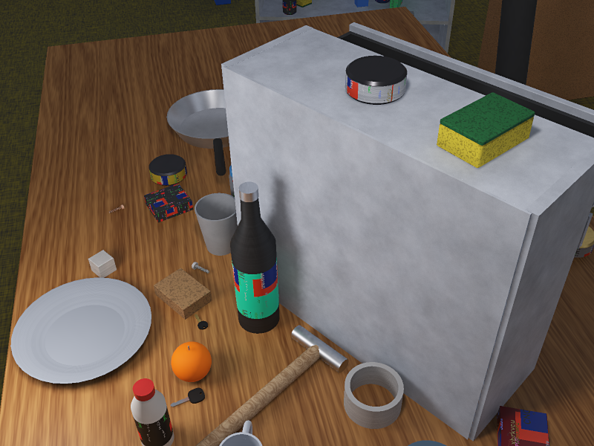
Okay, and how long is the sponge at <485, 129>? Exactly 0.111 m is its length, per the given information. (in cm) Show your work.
Physical size = 11.1 cm (given)
No estimate is needed, so the answer is 11.1 cm.
